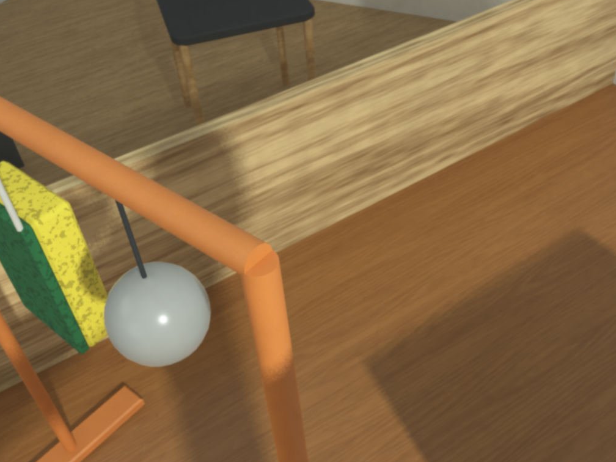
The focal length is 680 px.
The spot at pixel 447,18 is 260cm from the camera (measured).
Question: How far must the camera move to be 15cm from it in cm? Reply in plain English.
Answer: It works out to 245cm.

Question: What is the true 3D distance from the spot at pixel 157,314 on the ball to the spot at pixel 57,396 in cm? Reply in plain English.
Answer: Straight line: 48.8cm.

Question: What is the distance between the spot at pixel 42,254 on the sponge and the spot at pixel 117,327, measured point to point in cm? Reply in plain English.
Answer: I get 10.6cm.

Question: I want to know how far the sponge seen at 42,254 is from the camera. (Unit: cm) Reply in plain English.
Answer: Depth: 32.1cm.

